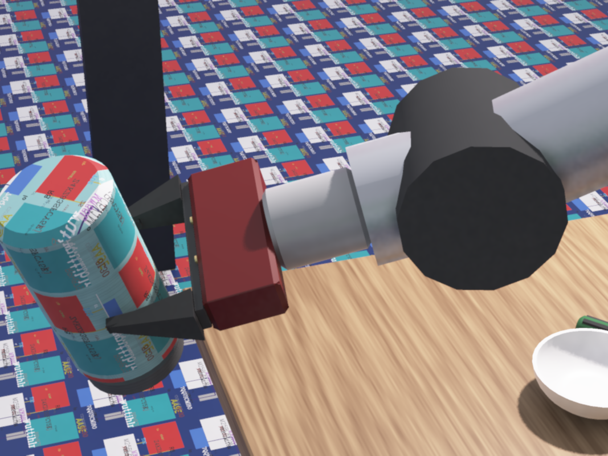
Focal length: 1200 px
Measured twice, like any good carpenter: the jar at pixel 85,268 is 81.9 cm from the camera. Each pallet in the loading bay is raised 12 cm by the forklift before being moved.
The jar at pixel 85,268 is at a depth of 81.9 cm.
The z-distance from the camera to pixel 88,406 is 247.4 cm.
